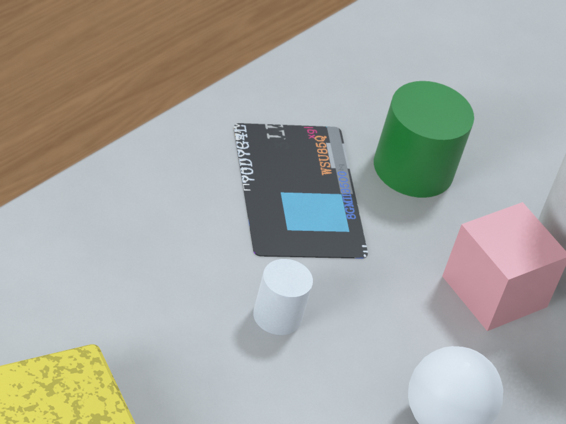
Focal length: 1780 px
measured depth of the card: 33 inches
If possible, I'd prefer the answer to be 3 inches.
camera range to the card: 33 inches
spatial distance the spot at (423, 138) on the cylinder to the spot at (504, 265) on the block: 3 inches
